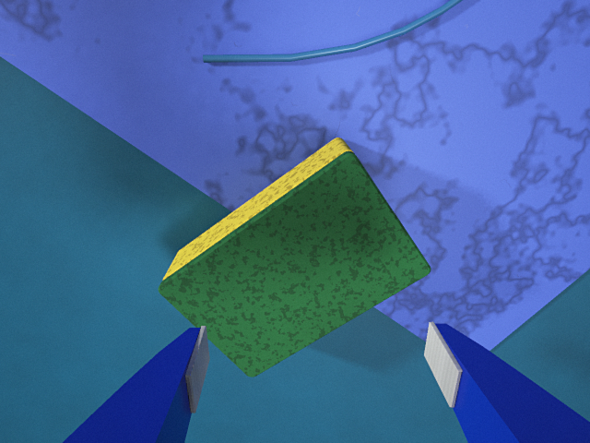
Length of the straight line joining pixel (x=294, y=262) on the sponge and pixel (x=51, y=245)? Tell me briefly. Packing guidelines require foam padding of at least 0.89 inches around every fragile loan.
About 5.7 inches.

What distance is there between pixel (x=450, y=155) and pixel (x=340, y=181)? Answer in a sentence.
I'd say 2.9 inches.

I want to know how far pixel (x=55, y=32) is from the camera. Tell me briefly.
Estimated at 6.5 inches.

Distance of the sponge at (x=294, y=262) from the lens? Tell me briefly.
About 6.8 inches.

